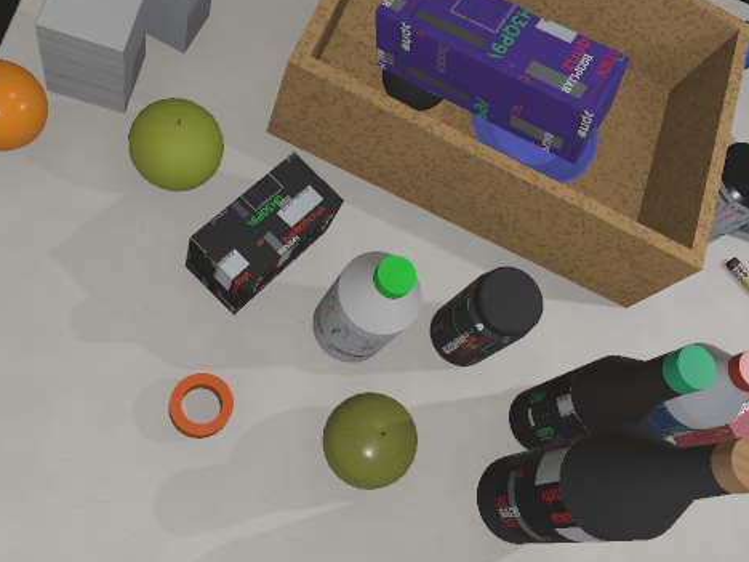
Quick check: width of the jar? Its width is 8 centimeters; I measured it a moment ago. 8 centimeters, going by the figure you gave.
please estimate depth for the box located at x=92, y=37 84.9 centimeters from the camera.
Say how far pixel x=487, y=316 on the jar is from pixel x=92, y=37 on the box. I get 52.1 centimeters.
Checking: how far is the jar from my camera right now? Depth: 85.3 centimeters.
